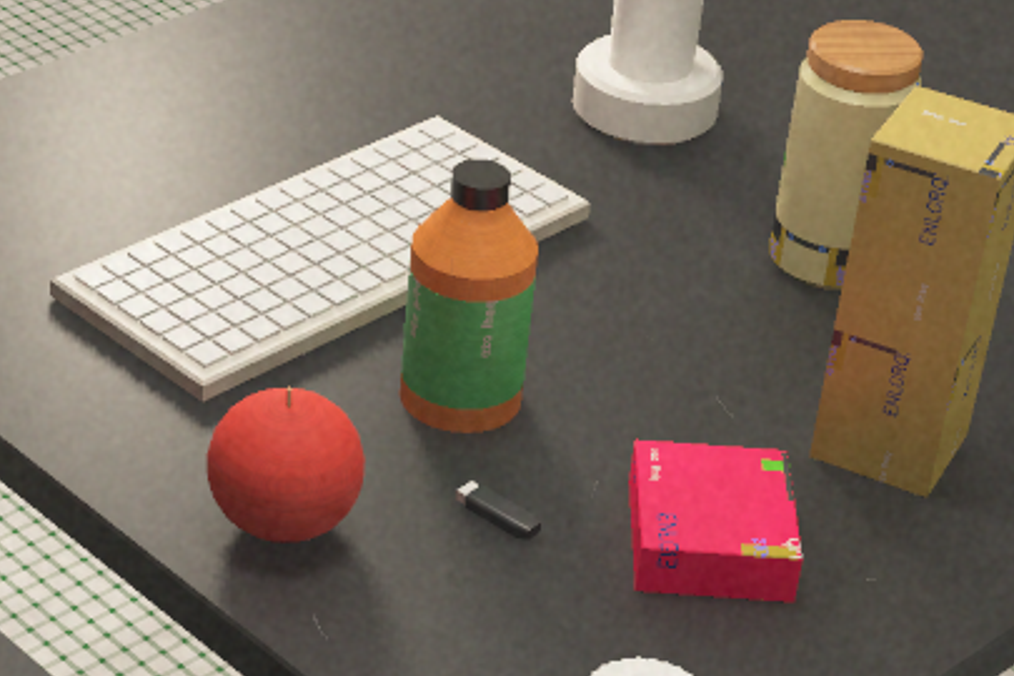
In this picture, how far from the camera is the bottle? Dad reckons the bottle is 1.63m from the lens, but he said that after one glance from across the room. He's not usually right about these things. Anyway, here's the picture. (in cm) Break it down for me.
Physical size: about 6.3 cm
Endpoints: (410, 290), (532, 300)
Apparent size = sqrt((532 - 410)^2 + (300 - 290)^2) = 122 px
Focal length: about 2650 px
Depth = focal length * physical size / apparent size = 2650 * 6.3 / 122 = 136.8 cm
